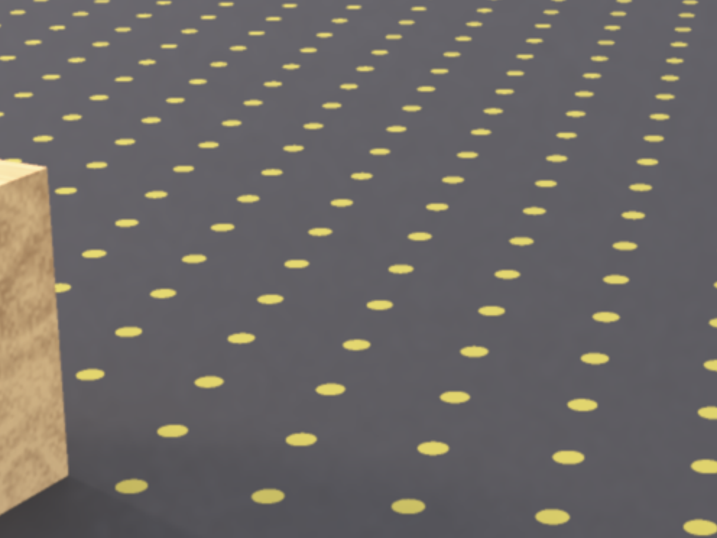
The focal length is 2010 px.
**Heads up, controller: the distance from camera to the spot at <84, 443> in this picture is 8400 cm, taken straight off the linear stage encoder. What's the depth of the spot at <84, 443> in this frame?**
Roughly 26.8 cm. The 8400 cm figure must have the wrong number or unit.

